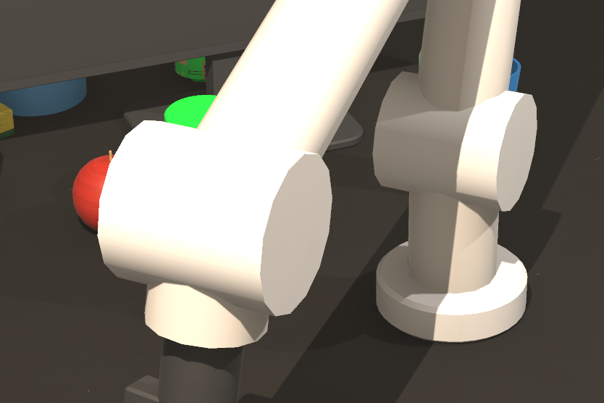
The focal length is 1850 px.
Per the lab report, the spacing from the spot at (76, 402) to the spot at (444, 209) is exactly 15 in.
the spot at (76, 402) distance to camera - 65.8 in
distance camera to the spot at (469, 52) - 65.2 in
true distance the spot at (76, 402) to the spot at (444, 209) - 15 in
